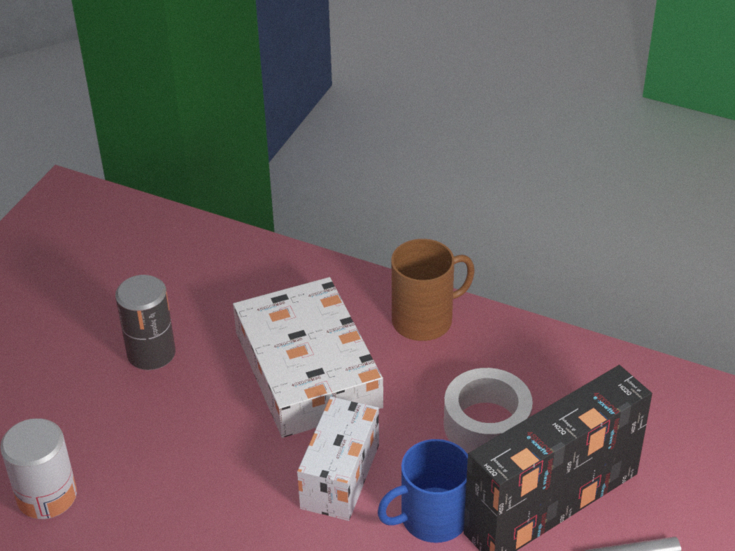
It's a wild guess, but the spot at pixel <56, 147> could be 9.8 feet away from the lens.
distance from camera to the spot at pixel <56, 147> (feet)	11.9
